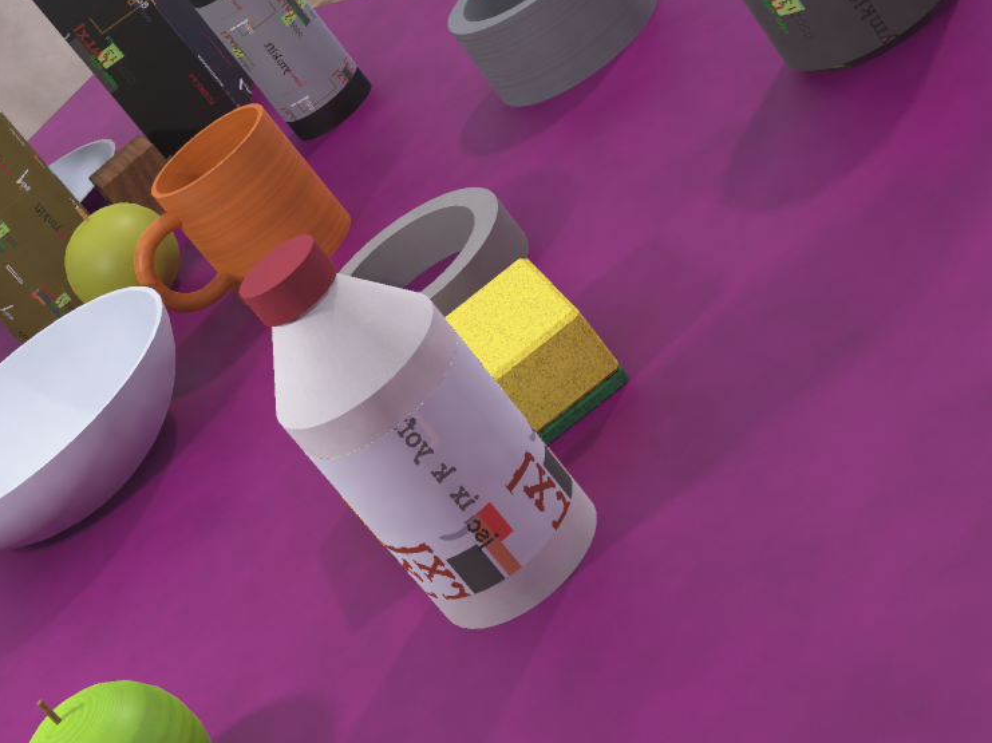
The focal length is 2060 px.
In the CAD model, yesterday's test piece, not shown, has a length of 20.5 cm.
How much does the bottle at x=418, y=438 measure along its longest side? 14.7 cm.
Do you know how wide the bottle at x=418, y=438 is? 6.2 cm.
